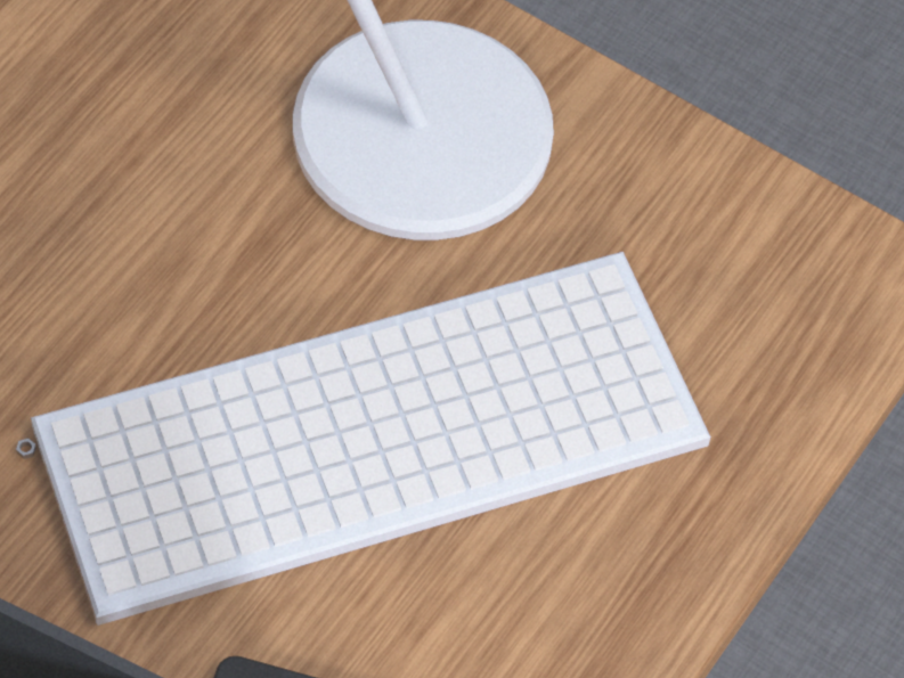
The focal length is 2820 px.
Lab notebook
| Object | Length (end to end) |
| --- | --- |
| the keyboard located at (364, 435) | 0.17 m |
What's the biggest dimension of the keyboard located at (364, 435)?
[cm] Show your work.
Real size ≈ 17.0 cm (as stated)
Answer: 17.0 cm
